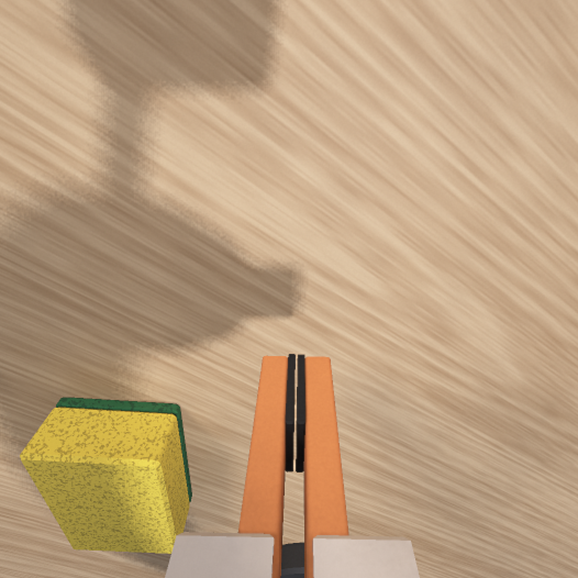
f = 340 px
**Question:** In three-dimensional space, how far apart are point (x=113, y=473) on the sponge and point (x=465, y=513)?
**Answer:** approximately 10 inches

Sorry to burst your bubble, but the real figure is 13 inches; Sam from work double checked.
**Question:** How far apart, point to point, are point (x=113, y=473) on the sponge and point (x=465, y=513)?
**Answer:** 13 inches

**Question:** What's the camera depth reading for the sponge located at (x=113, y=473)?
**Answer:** approximately 8.7 inches

